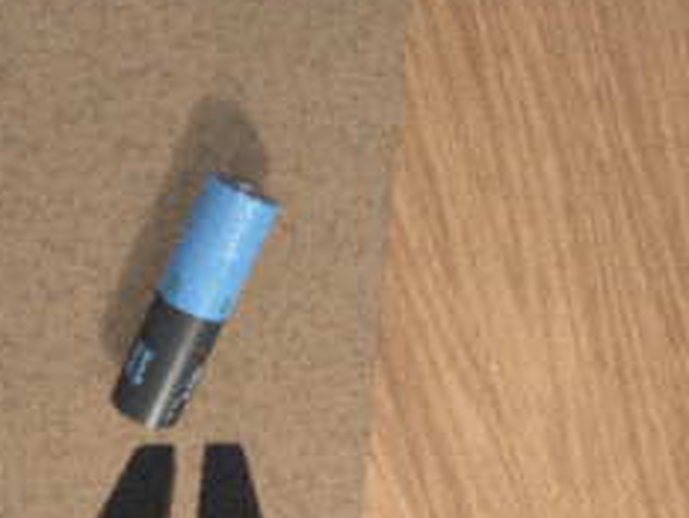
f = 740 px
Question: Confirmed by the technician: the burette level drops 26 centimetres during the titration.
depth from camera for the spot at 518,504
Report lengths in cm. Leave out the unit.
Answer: 30.9

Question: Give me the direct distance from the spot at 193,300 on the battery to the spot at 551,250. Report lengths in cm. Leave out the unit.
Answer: 14.5

